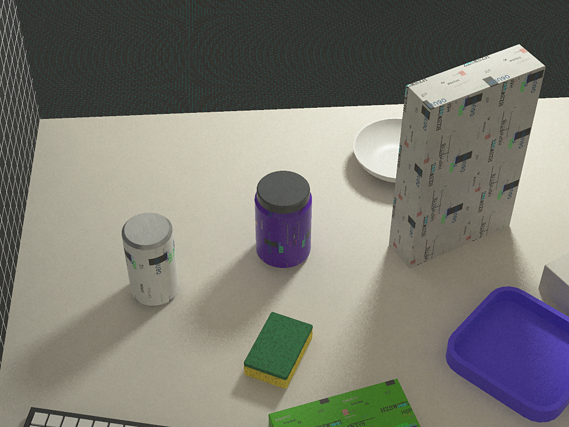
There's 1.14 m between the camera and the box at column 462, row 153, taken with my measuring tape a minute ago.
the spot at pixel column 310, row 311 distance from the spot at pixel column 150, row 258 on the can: 0.2 m.
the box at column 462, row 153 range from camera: 1.14 m.
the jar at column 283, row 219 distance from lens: 1.18 m.
